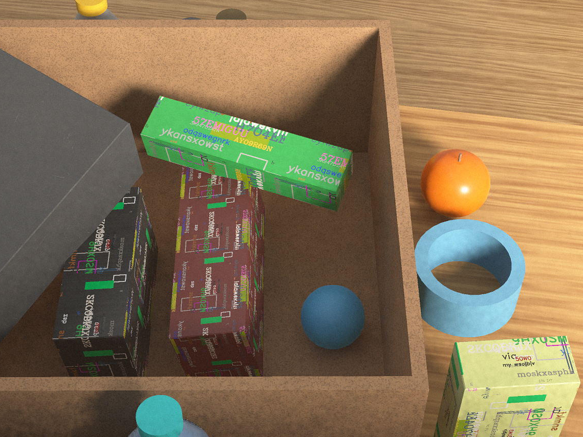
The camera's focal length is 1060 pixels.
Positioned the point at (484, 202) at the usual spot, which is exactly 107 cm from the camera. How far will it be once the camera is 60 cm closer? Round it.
47 cm

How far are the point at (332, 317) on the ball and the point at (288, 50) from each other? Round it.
26 cm

